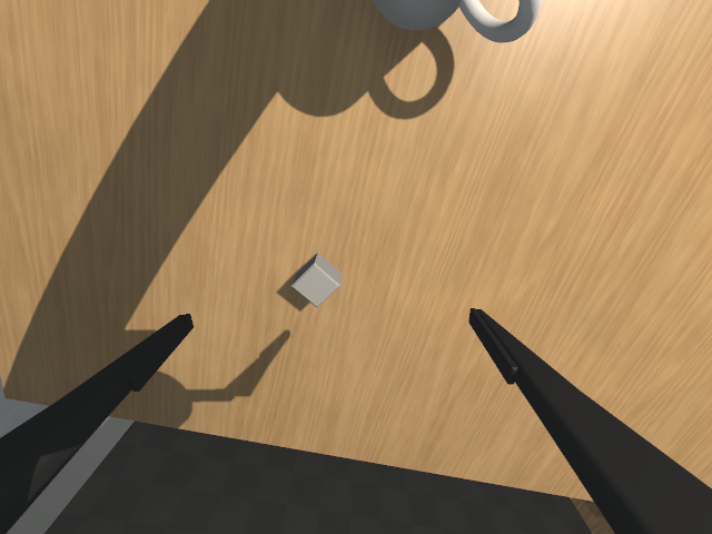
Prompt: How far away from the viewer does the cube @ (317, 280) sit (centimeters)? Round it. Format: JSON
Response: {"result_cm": 24}

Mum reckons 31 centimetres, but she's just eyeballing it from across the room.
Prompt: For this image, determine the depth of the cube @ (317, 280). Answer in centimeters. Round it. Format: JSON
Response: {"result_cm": 24}

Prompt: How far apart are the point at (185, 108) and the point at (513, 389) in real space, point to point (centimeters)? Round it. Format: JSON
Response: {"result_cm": 39}

